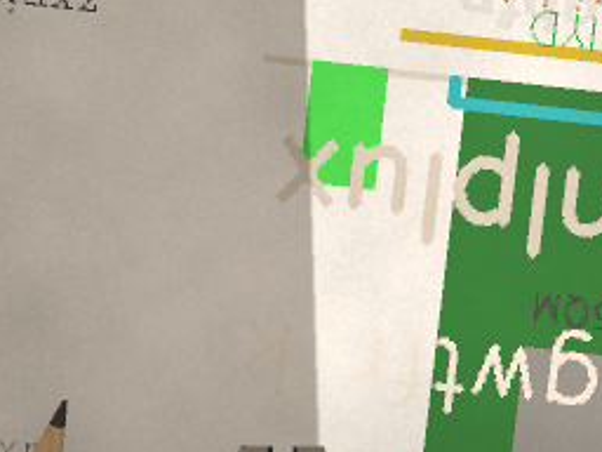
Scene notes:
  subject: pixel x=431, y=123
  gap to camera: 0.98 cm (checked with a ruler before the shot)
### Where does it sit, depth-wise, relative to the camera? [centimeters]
It looks closer to 16.9 cm, so I'd double-check that 0.98 cm.

